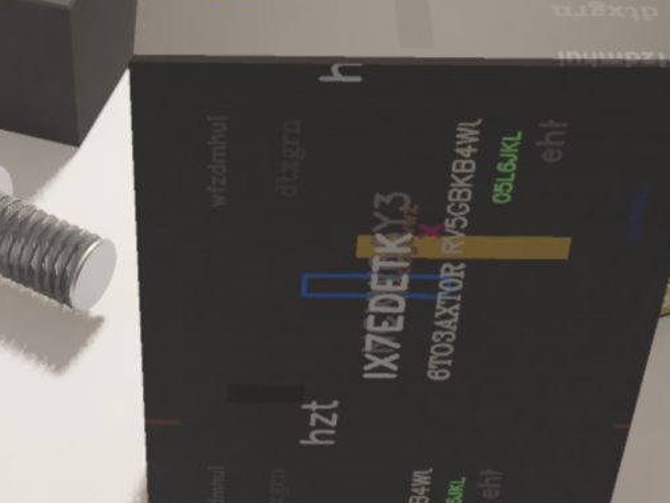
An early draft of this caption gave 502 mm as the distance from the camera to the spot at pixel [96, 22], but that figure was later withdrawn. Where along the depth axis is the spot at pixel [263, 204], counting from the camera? Roughly 280 mm.
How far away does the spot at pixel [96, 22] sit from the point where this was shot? Roughly 475 mm.
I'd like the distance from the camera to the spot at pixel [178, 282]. Roughly 292 mm.
